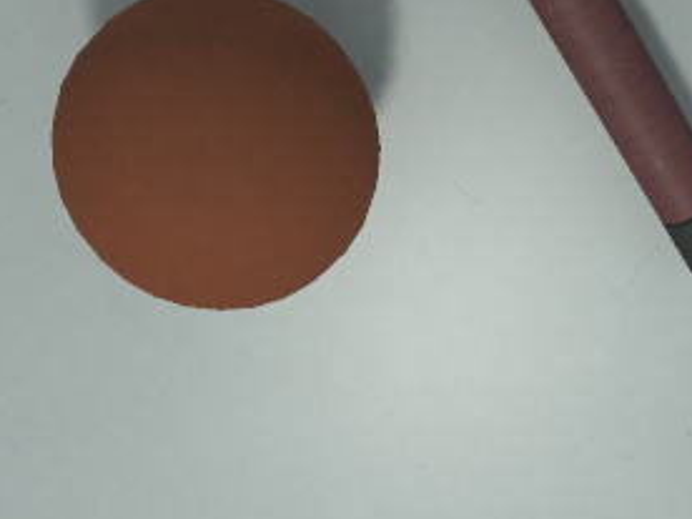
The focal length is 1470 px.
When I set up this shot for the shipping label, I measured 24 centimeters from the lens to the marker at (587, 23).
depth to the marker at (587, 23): 24 centimeters
